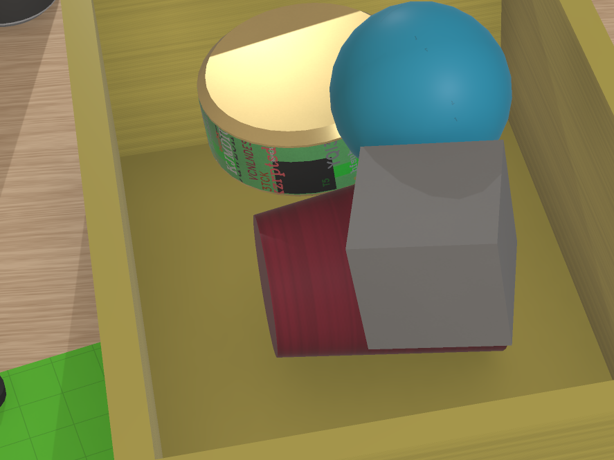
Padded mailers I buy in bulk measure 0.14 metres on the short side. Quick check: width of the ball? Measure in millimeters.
64 millimetres
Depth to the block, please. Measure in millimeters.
583 millimetres
